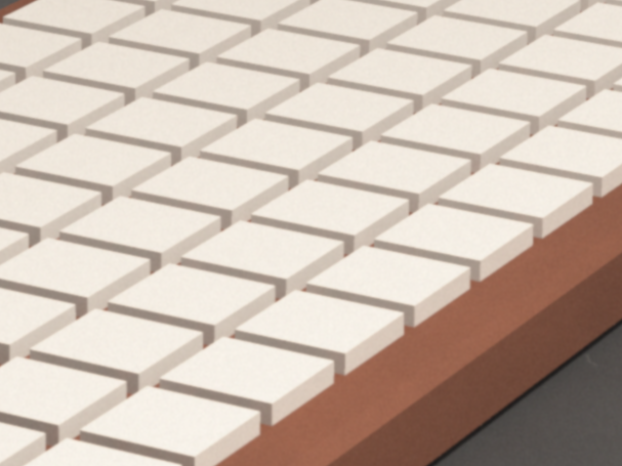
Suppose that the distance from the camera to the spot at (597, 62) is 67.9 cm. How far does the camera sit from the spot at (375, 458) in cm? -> Approximately 56 cm.
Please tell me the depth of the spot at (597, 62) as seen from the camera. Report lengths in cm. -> 67.9 cm.
